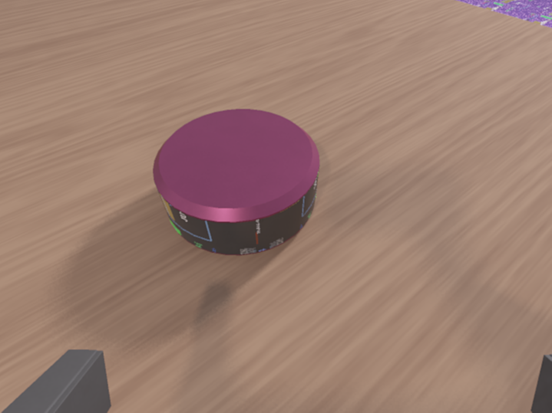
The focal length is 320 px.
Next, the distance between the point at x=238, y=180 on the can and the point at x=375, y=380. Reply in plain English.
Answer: The vector from the point at x=238, y=180 on the can to the point at x=375, y=380 has a length of 0.101 meters.
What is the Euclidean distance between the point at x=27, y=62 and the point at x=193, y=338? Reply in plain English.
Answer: The 3D distance between the point at x=27, y=62 and the point at x=193, y=338 comes to 0.326 meters.
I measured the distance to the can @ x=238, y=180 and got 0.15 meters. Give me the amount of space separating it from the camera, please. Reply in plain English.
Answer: The depth at the can @ x=238, y=180 is 0.15 meters.
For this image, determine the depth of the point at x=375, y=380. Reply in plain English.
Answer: The point at x=375, y=380 sits 0.127 meters from the camera.
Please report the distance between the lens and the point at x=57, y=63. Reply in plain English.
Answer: The camera sees the point at x=57, y=63 at a depth of 0.304 meters.
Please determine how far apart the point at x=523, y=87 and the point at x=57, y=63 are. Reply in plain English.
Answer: From the point at x=523, y=87 to the point at x=57, y=63 it is 0.414 meters.
